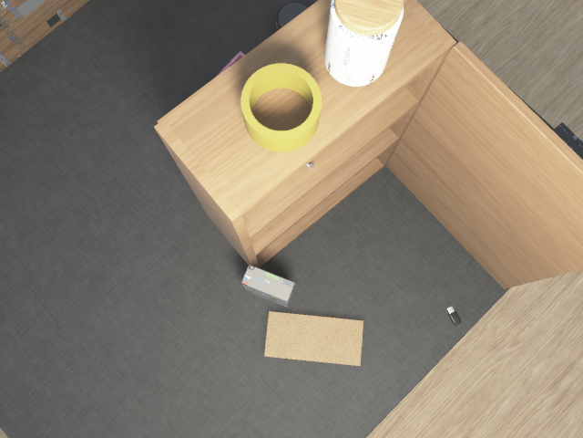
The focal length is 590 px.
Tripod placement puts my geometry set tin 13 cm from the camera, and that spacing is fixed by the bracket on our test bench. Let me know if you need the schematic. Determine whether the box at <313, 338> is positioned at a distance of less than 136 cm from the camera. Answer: yep
